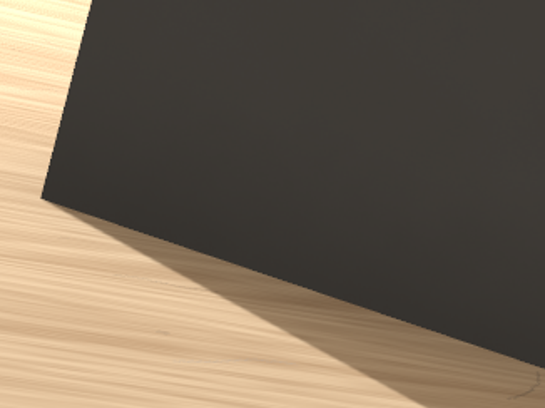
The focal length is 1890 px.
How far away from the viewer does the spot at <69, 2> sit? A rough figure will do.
77 centimeters.
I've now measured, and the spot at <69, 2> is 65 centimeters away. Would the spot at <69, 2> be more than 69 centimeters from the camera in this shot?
No.
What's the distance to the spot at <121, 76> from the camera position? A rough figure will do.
37 centimeters.
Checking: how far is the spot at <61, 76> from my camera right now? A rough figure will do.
52 centimeters.
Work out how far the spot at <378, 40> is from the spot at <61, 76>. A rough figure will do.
17 centimeters.
